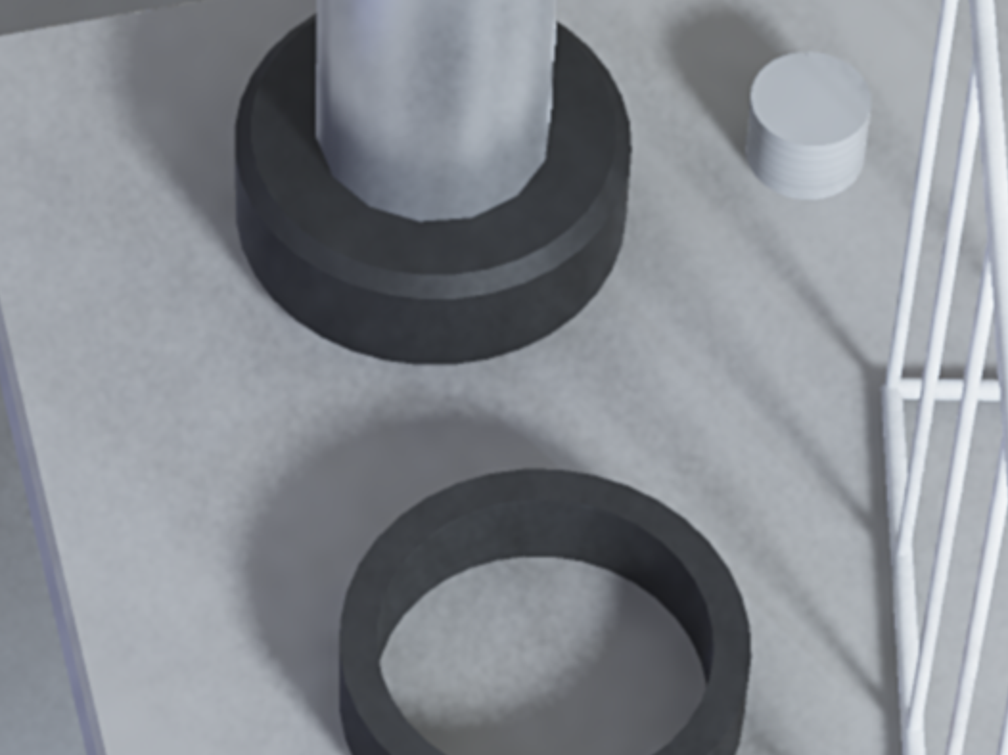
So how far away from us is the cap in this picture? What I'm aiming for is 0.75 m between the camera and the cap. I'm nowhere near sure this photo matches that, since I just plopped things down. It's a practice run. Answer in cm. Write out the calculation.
True span ≈ 2.8 cm
Opposite edges: (750, 119), (866, 132)
Span in pixels = √((866 − 750)² + (132 − 119)²) = 117 px
Focal length ≈ 5350 px
Distance = focal length × true span ÷ span in pixels = 5350 × 2.8 ÷ 117 = 128.0 cm
